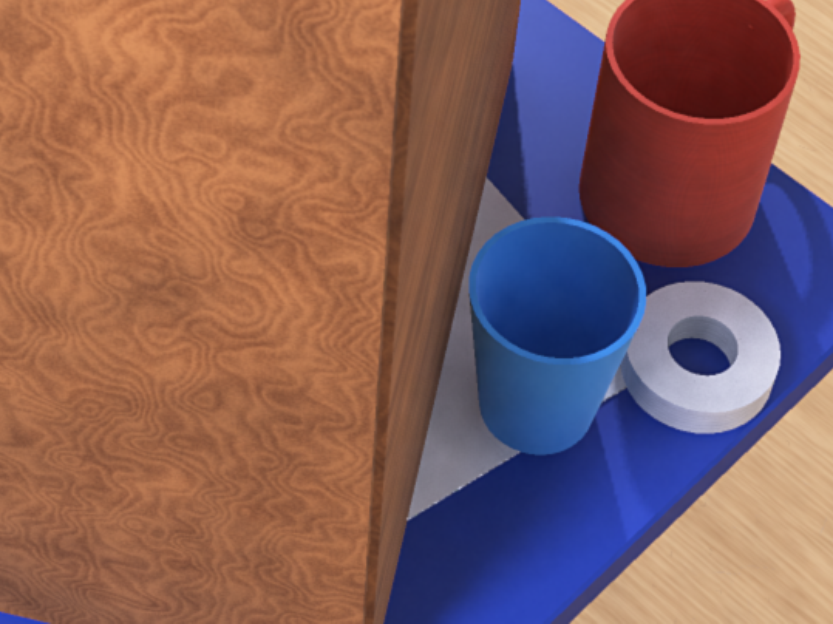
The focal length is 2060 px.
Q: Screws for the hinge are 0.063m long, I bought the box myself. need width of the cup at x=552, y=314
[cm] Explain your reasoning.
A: Distance from the camera ≈ 87.3 cm
Endpoints: (470, 297), (617, 368)
Size in pixels = √((617 − 470)² + (368 − 297)²) = 163 px
True size = distance from the camera × size in pixels ÷ focal length = 87.3 × 163 ÷ 2060 = 6.9 cm
